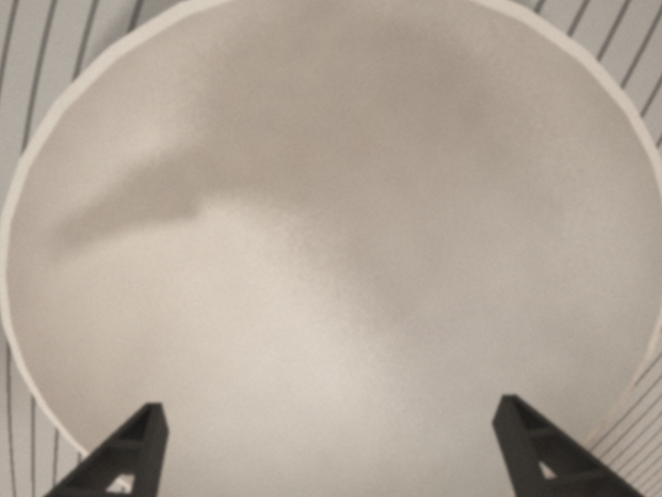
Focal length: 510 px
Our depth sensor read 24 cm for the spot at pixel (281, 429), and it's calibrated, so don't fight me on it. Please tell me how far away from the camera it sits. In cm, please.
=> 24
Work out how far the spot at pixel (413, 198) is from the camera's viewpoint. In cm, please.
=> 20.6
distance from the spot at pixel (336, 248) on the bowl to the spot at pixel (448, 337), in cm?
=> 7.2
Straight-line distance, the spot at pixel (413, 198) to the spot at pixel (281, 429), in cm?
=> 12.9
